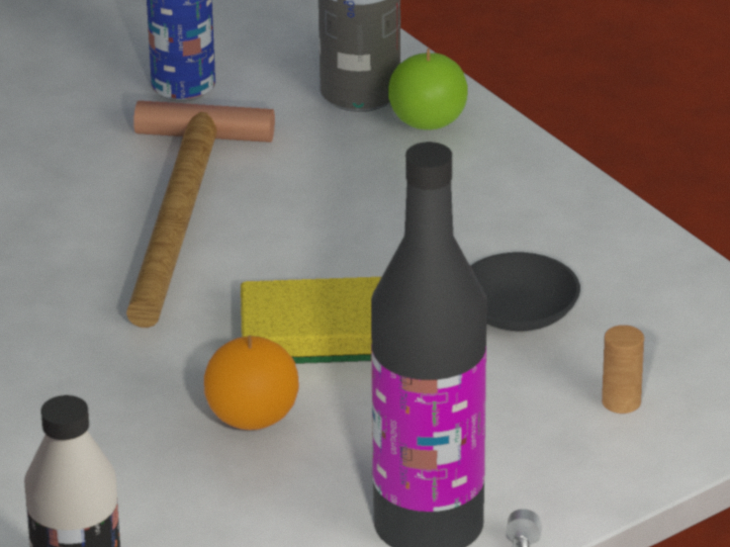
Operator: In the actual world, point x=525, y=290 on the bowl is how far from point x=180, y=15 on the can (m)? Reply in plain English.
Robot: Straight line: 0.39 meters.
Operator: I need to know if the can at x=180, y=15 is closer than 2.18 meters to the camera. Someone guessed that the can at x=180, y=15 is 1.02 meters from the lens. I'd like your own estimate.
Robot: No
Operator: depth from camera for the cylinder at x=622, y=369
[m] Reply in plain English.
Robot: Roughly 2.36 meters from the viewpoint.
